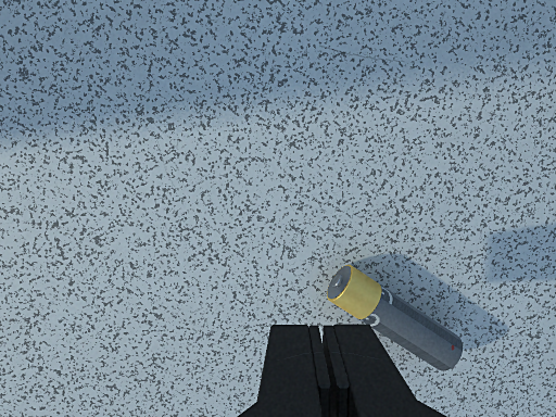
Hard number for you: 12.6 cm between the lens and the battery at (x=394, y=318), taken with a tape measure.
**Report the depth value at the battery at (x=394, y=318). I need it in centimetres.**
It's 12.6 cm, as stated.

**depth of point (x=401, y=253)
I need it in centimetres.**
It's 13.6 cm away.

